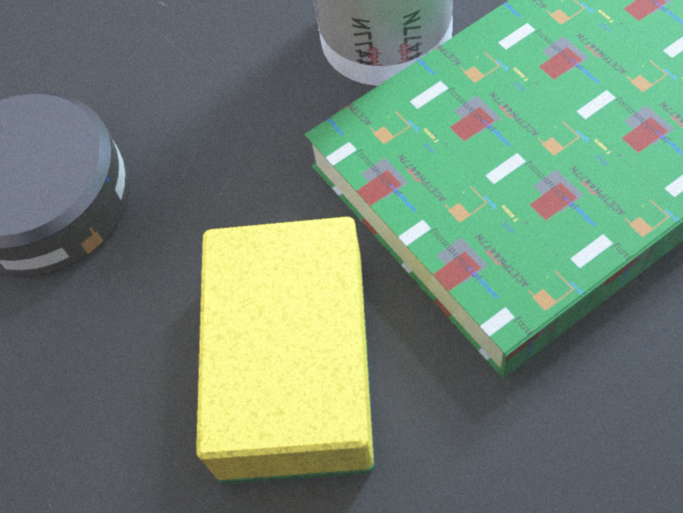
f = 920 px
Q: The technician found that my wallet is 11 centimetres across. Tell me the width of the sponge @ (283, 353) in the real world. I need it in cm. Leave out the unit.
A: 6.5
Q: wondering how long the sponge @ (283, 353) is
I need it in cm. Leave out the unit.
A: 10.3
